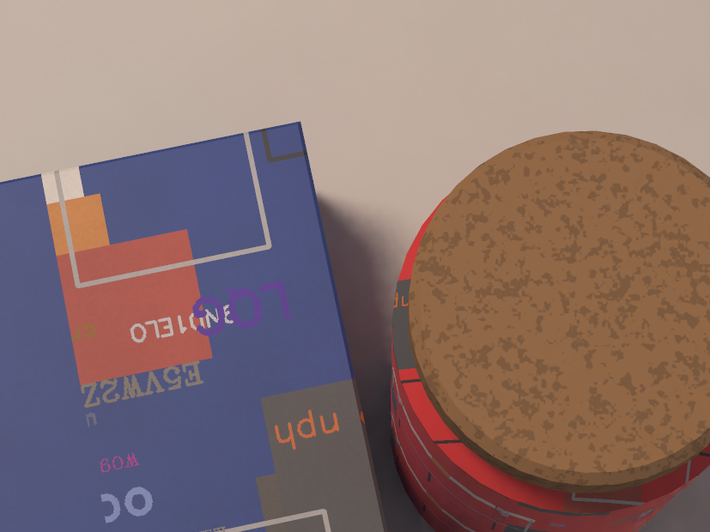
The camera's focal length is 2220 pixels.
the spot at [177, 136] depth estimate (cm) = 55.6
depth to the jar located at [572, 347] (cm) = 38.9
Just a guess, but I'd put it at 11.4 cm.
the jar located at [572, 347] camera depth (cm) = 38.9
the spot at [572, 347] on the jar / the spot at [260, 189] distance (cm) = 12.2
